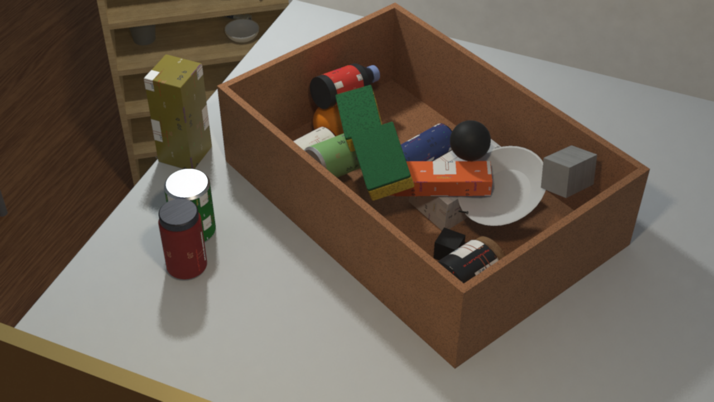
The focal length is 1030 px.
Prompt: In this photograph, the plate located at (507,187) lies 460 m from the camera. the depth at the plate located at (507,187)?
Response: About 1.7 m, going by the photo. Is 460 m a typo?

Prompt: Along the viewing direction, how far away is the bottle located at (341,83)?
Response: 1.8 m

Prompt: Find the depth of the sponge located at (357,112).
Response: 1.7 m

